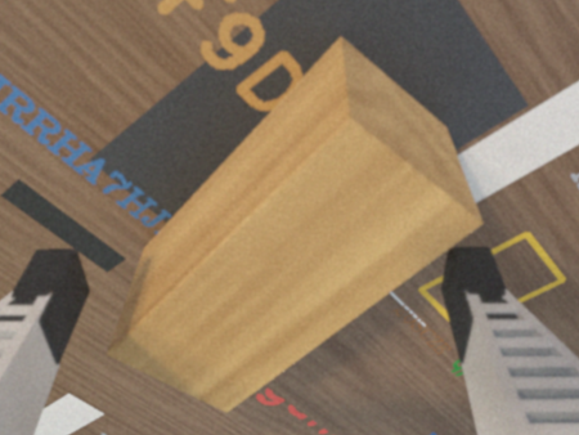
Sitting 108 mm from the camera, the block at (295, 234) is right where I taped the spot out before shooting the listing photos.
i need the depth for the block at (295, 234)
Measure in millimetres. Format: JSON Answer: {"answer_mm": 108}
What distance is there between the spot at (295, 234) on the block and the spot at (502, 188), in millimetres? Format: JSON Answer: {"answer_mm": 65}
